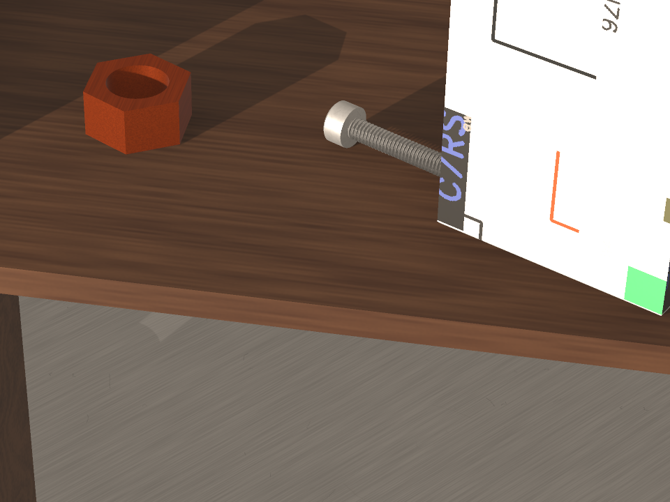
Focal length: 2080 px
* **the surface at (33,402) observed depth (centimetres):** 88.1
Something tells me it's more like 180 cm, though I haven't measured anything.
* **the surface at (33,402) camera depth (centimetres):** 88.1
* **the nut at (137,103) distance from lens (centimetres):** 53.9
